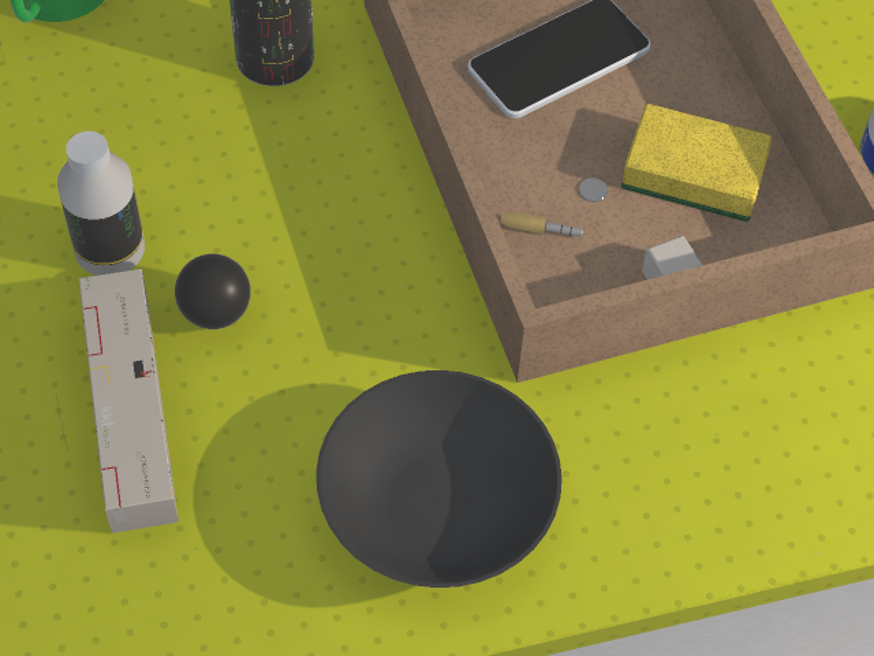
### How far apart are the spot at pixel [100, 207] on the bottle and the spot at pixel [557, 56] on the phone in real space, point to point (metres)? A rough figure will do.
The 3D distance between the spot at pixel [100, 207] on the bottle and the spot at pixel [557, 56] on the phone comes to 0.4 metres.

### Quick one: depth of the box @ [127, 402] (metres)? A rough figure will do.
The box @ [127, 402] is at a depth of 1.2 metres.

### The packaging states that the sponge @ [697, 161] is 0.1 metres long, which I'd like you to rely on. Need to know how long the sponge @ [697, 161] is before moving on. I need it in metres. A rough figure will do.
The span of the sponge @ [697, 161] along its longest direction is 0.1 metres.

